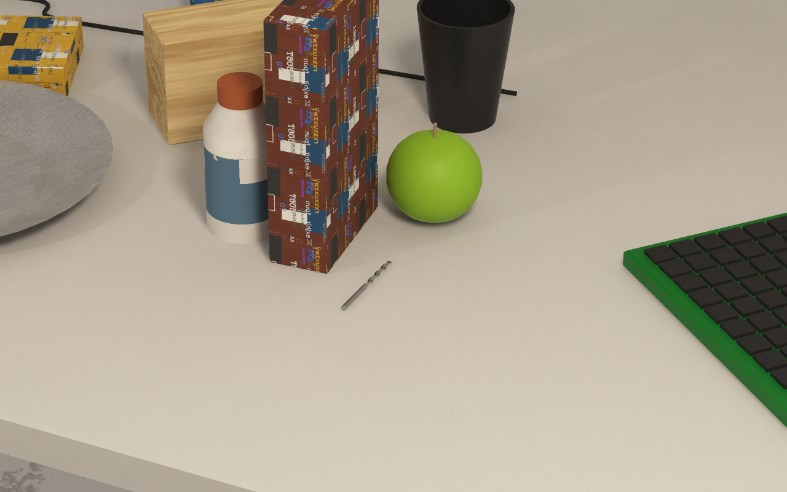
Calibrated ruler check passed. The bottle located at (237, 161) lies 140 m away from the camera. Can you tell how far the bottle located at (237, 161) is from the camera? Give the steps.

140 m can't be right, so I'll go by the picture.
True size ≈ 4.2 cm
Edge pixels: (204, 158), (266, 157)
Size in the image = √((266 − 204)² + (158 − 157)²) = 62 px
Focal length ≈ 2110 px
Distance = focal length × true size / size in the image = 2110 × 4.2 / 62 = 142.9 cm
